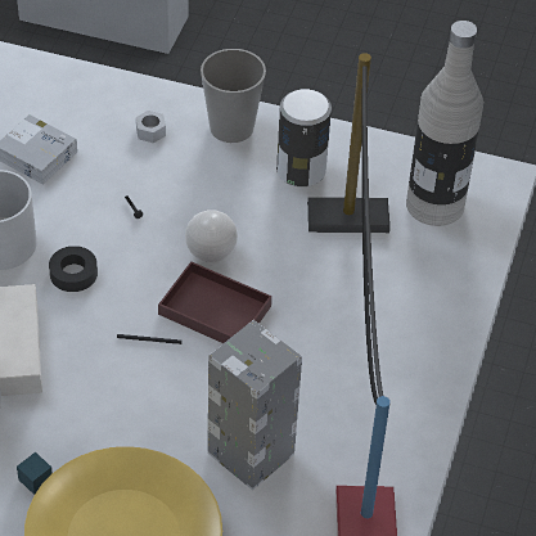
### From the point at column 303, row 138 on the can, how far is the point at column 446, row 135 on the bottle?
0.19 m

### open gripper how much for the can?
0.06 m

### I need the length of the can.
0.13 m

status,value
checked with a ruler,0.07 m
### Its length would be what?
0.07 m

